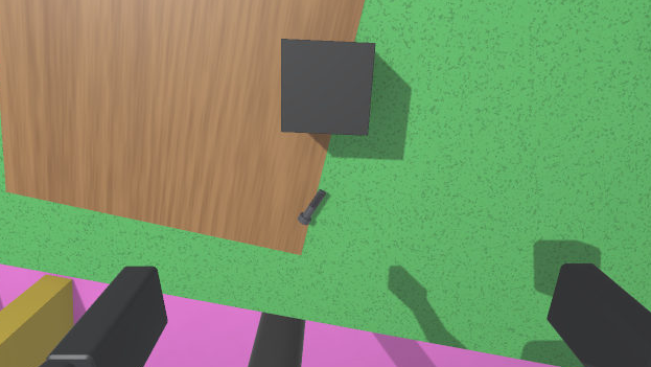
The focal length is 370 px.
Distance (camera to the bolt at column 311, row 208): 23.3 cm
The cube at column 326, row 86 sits 17.2 cm from the camera.
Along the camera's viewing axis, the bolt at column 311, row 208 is 23.3 cm out.
